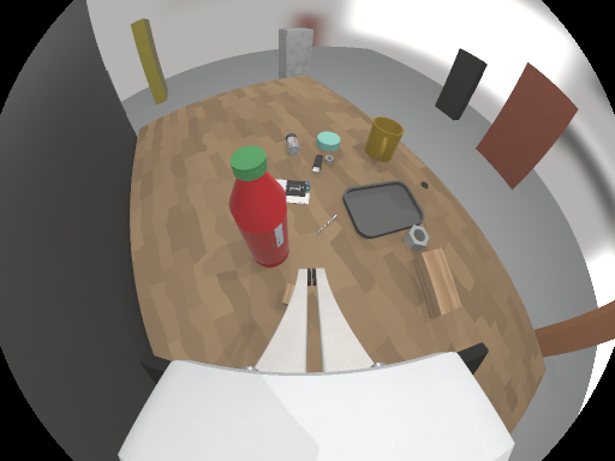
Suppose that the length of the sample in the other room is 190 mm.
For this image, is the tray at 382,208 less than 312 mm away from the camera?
No.
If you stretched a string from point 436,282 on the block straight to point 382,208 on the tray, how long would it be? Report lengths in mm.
170
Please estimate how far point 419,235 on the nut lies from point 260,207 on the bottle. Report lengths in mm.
300
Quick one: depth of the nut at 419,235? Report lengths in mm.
341
